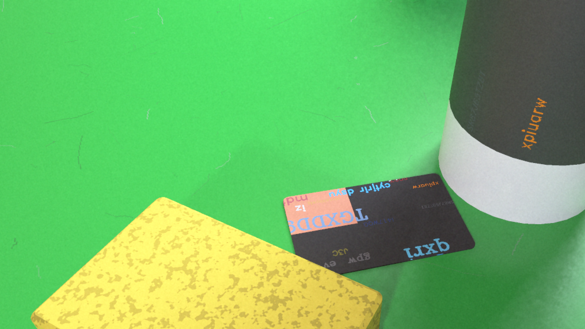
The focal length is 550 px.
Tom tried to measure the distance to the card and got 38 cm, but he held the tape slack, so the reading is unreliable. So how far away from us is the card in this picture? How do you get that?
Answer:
True span ≈ 8.6 cm
Edges: (292, 239), (458, 211)
Span in the image = sqrt((458 - 292)^2 + (239 - 211)^2) = 168 px
Distance from the camera = focal length * true span / span in the image = 550 * 8.6 / 168 = 28.2 cm
